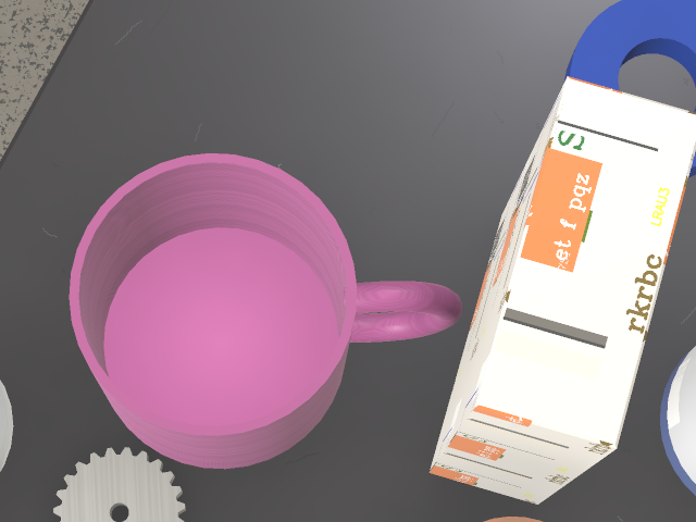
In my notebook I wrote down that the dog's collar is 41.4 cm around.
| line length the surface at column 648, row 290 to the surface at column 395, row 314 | 16.4 cm. |
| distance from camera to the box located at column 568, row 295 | 58.4 cm. |
